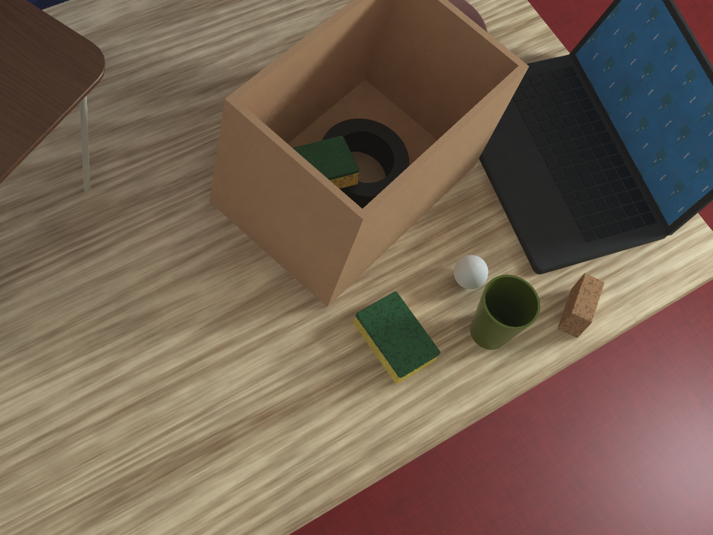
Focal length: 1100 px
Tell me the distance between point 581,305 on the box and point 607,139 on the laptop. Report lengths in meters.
0.3

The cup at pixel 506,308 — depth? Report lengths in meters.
1.3

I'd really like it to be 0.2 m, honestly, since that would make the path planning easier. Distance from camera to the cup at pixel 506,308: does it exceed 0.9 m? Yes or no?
yes

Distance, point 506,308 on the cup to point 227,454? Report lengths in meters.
0.4

